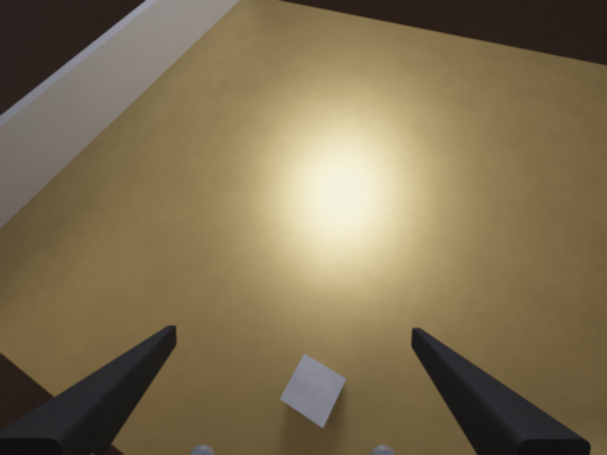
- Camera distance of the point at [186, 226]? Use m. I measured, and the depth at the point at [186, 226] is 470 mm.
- Depth: 0.47 m.
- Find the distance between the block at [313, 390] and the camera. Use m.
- Depth: 0.311 m.
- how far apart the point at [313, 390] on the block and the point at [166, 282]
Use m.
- I get 0.242 m.
